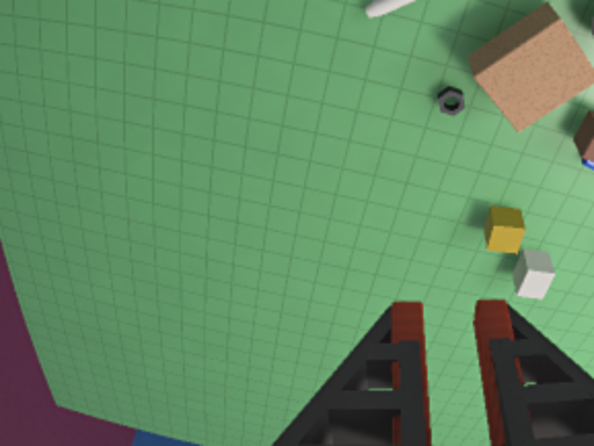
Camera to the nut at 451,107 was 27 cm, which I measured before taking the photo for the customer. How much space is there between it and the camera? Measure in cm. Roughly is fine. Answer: 27 cm.
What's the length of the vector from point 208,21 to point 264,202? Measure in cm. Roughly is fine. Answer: 11 cm.
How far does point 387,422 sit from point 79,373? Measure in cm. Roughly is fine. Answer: 50 cm.
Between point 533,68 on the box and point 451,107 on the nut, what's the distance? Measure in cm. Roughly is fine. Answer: 5 cm.
